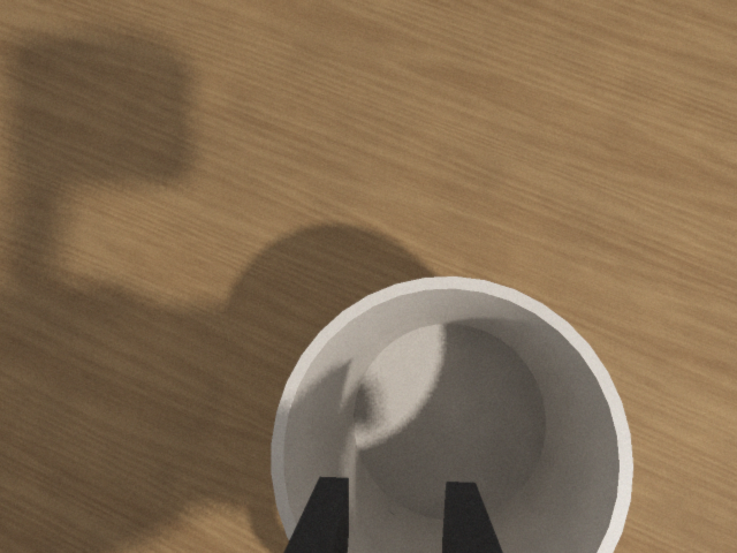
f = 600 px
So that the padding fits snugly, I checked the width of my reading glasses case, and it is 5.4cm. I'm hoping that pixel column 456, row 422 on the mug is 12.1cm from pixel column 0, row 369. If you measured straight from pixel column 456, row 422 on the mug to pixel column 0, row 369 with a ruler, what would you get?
about 20.4cm
